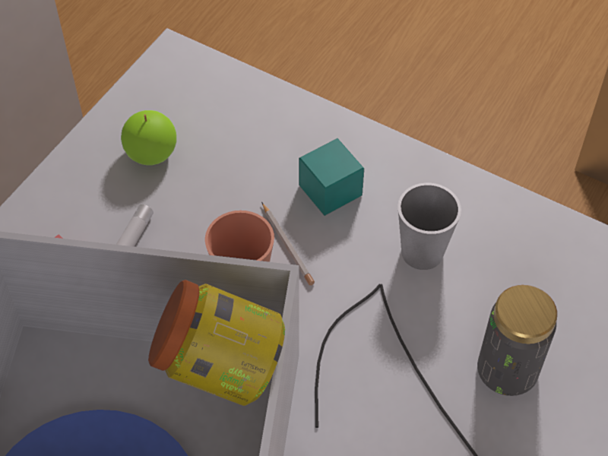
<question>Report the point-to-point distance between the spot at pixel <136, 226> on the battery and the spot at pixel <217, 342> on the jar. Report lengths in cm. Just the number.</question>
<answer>34</answer>
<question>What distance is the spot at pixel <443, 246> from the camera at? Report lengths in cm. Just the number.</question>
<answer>119.4</answer>
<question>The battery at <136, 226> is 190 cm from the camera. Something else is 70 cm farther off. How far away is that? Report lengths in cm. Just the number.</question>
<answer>260</answer>
